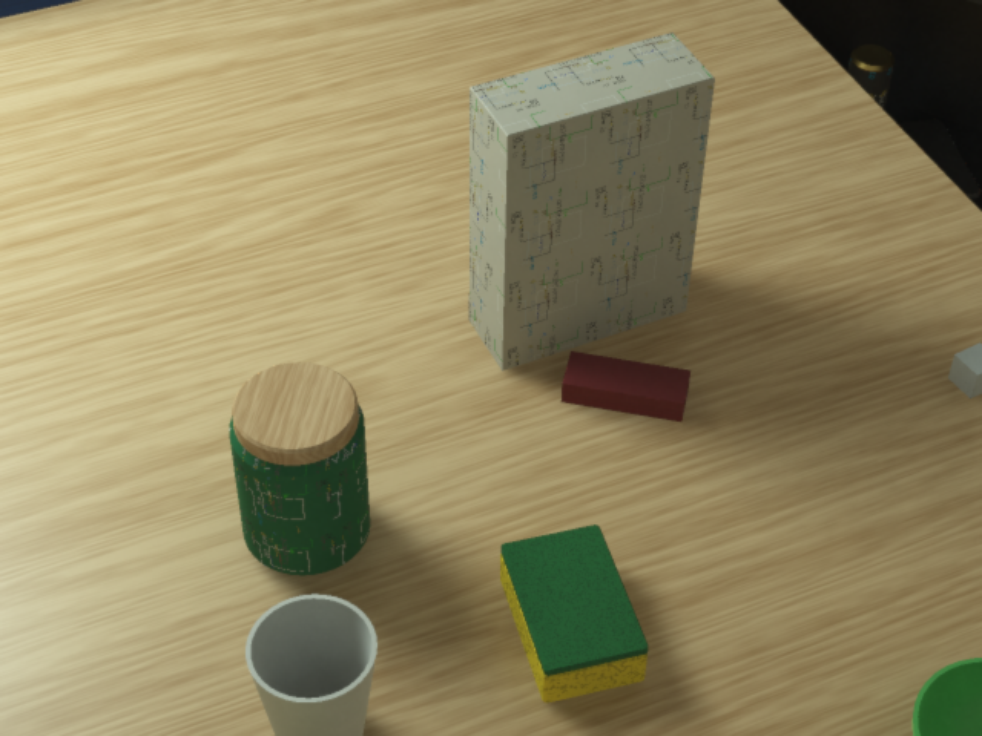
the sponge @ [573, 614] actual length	10.9 cm
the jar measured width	8.4 cm
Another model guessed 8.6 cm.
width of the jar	8.4 cm
